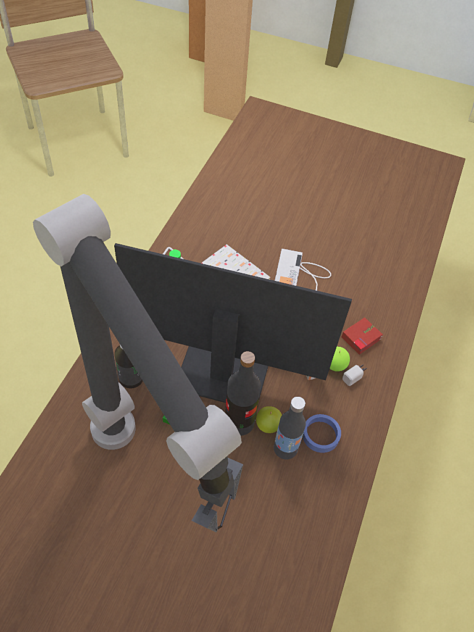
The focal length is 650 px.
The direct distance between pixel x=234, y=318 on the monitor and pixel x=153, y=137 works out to 2.14m.
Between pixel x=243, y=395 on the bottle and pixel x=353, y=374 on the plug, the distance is 0.37m.
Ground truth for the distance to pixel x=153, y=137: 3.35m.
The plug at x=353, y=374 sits 1.69m from the camera.
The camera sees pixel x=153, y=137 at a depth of 3.35m.
